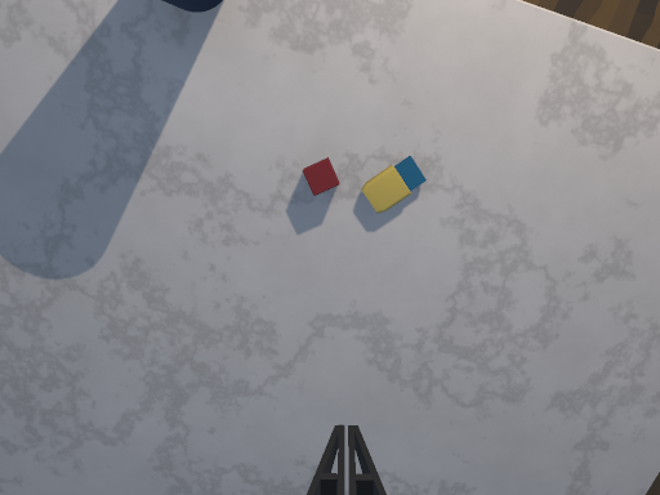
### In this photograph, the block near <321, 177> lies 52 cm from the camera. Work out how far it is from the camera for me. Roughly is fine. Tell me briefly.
I'll go with the given 52 cm.

